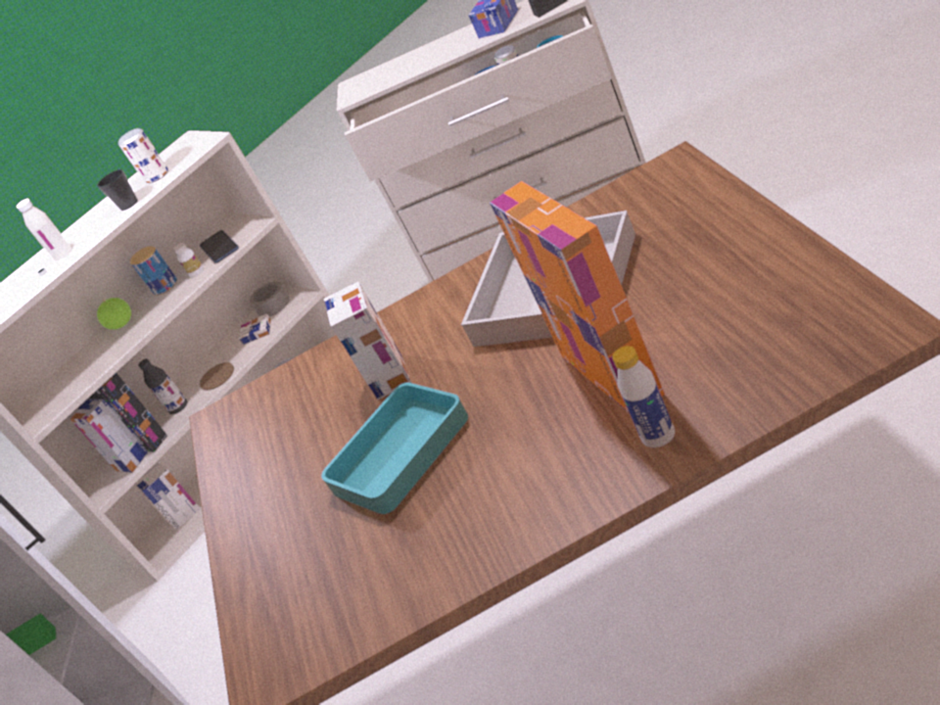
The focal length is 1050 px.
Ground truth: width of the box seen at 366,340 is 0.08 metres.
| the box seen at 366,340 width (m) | 0.08 |
